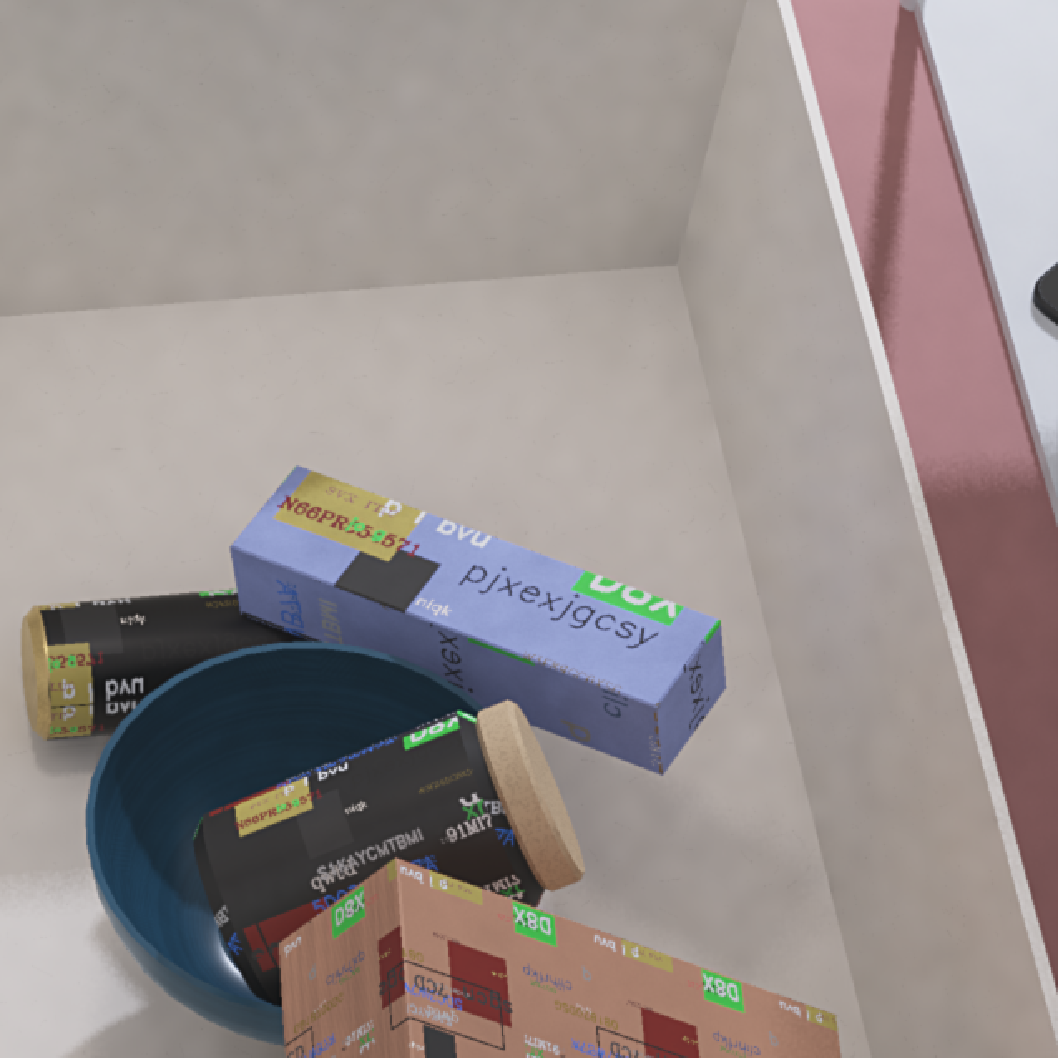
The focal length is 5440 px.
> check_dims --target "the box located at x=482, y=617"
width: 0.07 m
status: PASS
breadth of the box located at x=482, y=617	0.07 m
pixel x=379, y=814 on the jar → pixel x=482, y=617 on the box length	0.16 m
